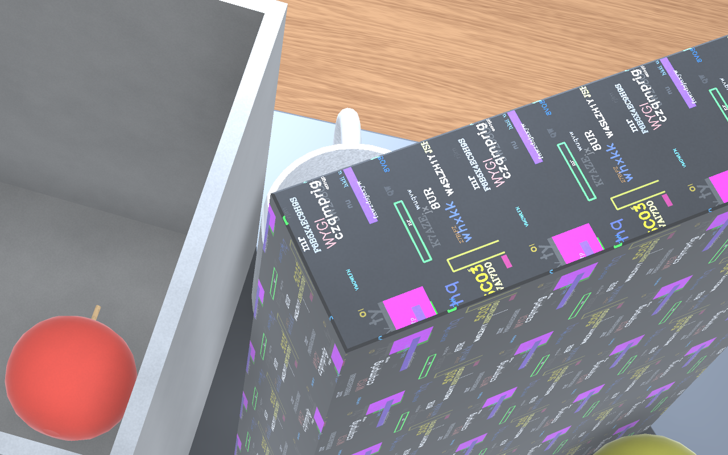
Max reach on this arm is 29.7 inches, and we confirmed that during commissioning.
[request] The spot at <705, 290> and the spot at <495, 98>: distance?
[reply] About 46.8 inches.
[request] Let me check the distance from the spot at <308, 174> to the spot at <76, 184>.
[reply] About 4.8 inches.
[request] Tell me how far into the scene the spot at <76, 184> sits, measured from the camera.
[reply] About 28.5 inches.
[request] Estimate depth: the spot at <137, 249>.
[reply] About 29 inches.
